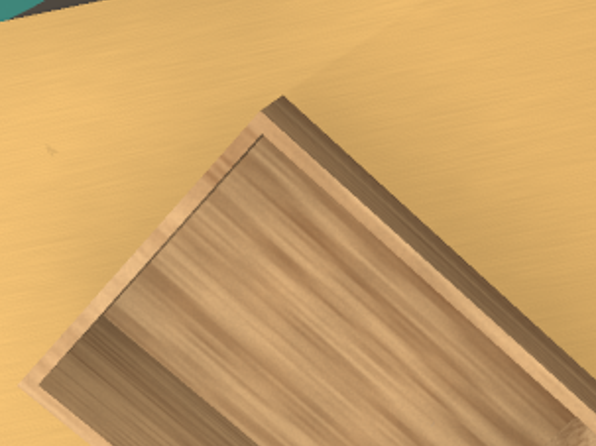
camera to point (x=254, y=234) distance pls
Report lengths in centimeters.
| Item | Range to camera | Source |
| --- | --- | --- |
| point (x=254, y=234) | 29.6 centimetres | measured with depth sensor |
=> 29.6 centimetres
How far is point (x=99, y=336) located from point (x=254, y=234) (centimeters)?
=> 5.9 centimetres
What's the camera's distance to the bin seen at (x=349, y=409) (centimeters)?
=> 30.6 centimetres
